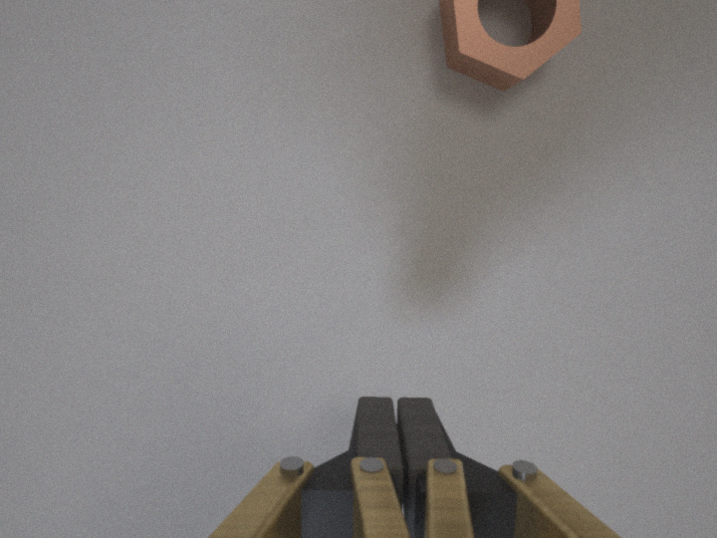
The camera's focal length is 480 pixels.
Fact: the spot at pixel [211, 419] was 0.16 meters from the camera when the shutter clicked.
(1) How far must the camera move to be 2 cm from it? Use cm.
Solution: 14 cm.
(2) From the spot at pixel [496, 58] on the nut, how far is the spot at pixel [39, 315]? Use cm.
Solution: 15.7 cm.
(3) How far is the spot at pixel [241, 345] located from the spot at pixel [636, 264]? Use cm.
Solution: 12.9 cm.
